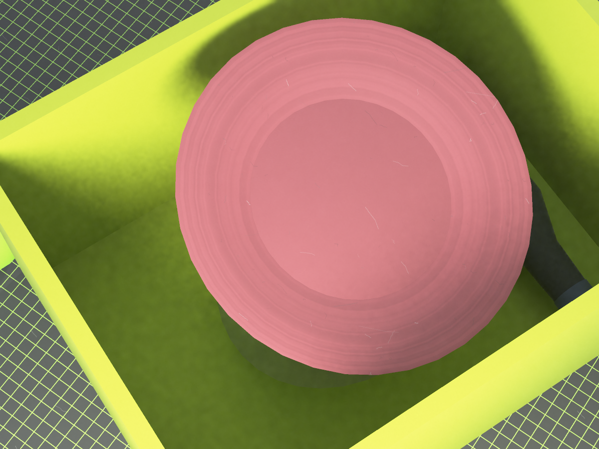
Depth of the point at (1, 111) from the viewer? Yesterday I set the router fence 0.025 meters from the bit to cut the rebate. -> Approximately 1.02 meters.
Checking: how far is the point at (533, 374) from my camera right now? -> I'd estimate 0.808 meters.
